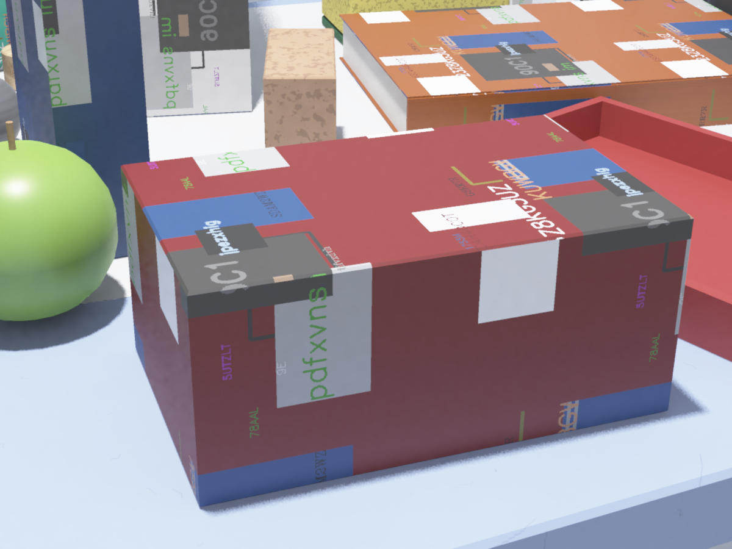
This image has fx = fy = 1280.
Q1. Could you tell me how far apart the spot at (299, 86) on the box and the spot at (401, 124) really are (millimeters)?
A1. About 100 mm

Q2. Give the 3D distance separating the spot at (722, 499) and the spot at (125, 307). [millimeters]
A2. About 227 mm

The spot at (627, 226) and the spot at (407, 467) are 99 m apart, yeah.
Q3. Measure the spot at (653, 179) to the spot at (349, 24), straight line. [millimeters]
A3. About 227 mm

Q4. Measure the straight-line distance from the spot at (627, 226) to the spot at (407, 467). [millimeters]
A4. About 99 mm, going by the photo. Is 99 m a typo?

